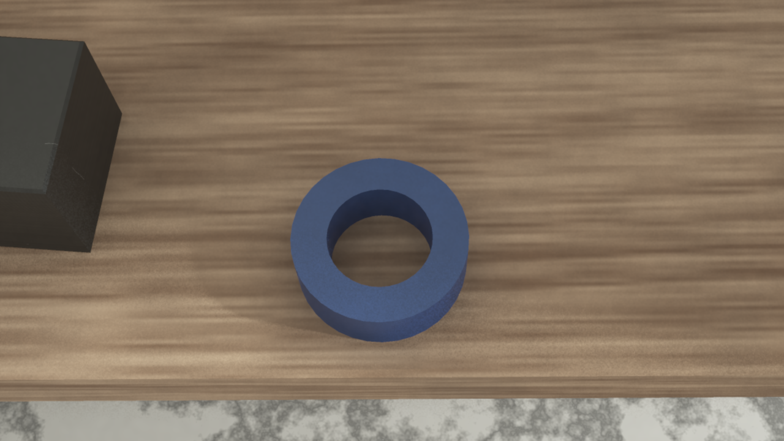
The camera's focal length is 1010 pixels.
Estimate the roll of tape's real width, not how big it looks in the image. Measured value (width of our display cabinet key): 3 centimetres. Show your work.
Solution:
Depth ≈ 30.2 cm
Edges: (296, 272), (467, 227)
Span in pixels = √((467 - 296)² + (272 - 227)²) = 177 px
Physical span = depth × span in pixels / focal length = 30.2 × 177 / 1010 = 5.3 cm
